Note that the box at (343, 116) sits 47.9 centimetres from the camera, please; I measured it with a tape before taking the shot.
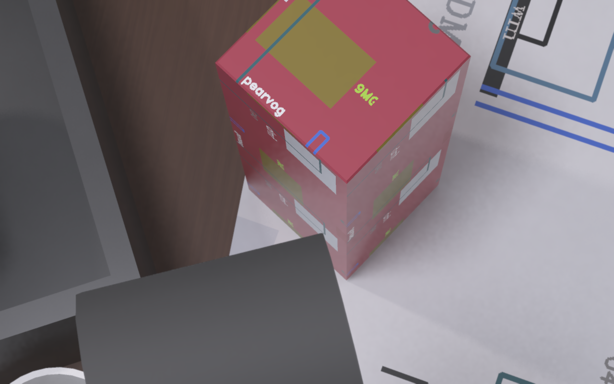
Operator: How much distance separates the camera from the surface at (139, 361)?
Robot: 29.3 centimetres from the camera.
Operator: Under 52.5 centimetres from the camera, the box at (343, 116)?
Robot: Yes
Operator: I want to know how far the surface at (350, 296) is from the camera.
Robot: The camera is 64.4 centimetres from the surface at (350, 296).
